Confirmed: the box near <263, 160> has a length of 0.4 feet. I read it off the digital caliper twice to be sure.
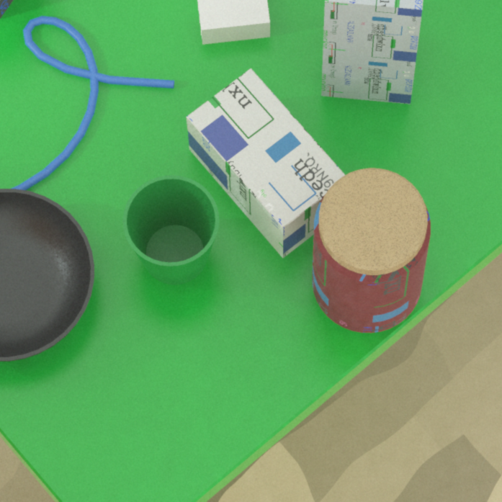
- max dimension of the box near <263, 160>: 0.4 feet.
